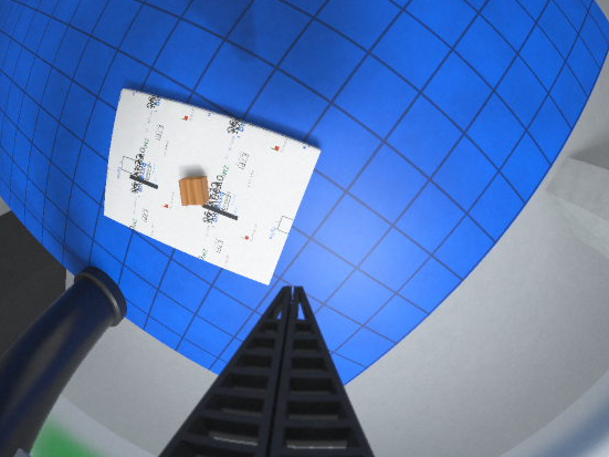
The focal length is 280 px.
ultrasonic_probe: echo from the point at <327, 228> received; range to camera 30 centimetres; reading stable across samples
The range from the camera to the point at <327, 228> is 30 centimetres.
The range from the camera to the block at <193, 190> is 26 centimetres.
